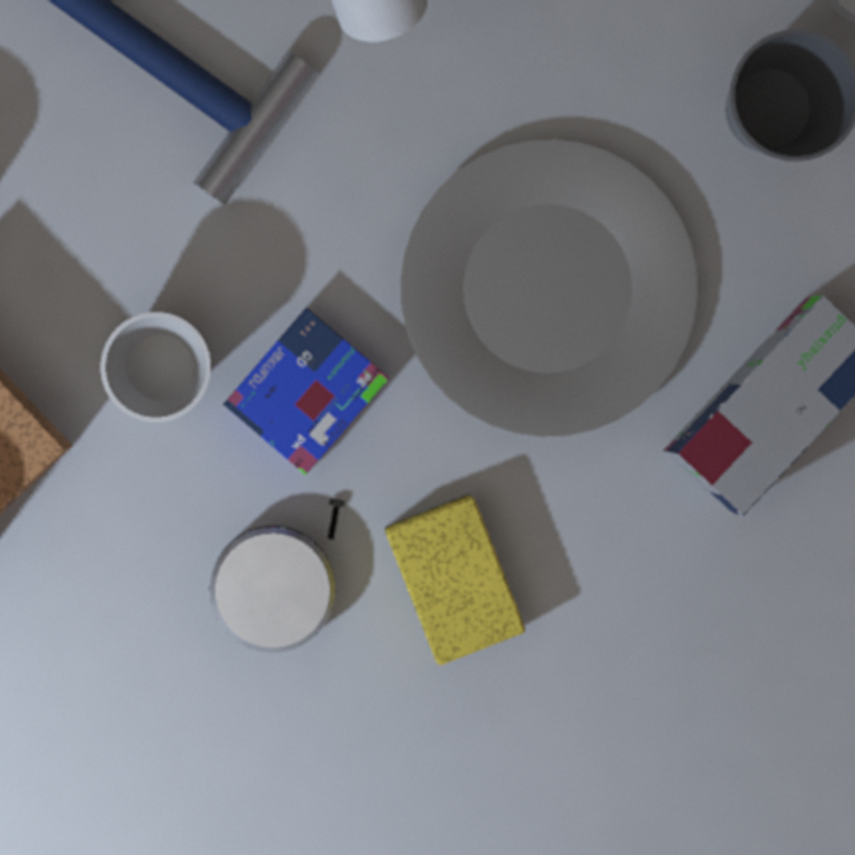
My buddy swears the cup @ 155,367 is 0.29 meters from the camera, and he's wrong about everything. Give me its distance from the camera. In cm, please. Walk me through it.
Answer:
True size ≈ 7.2 cm
Endpoints: (102, 366), (209, 366)
Apparent size = 209 - 102 = 107 px
Focal length ≈ 3130 px
Depth = focal length * true size / apparent size = 3130 * 7.2 / 107 = 210.6 cm
